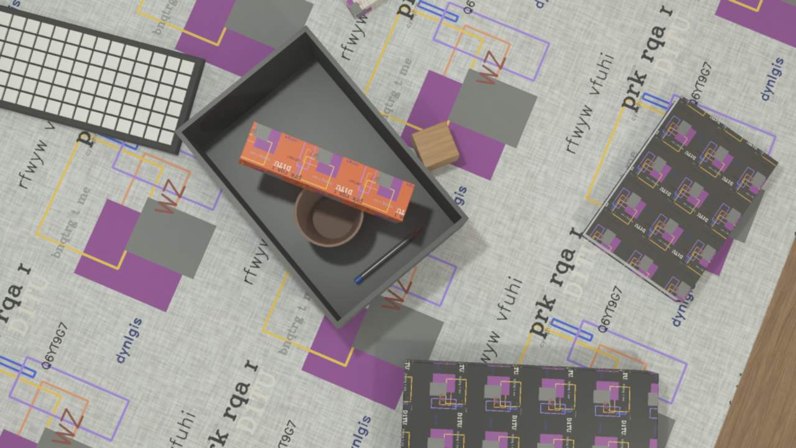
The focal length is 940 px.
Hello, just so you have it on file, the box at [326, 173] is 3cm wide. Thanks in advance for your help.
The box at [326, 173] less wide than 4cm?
yes
